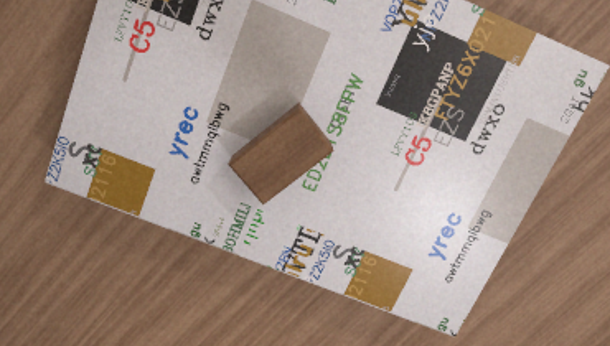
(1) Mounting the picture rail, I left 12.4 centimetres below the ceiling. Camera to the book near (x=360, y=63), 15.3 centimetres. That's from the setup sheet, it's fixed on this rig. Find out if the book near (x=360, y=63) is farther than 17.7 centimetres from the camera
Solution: No.
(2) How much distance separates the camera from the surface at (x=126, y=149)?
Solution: 15.9 centimetres.
